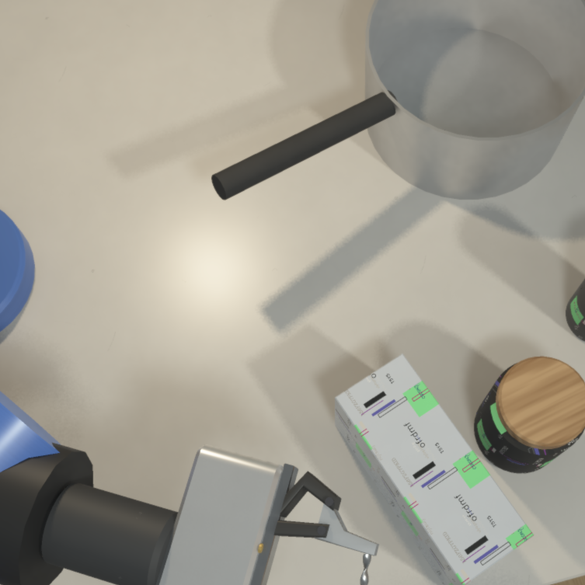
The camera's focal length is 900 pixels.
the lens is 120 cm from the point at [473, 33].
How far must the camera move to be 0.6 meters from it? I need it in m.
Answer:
0.6
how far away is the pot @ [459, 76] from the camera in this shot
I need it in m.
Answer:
1.177
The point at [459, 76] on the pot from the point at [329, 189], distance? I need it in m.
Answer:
0.236
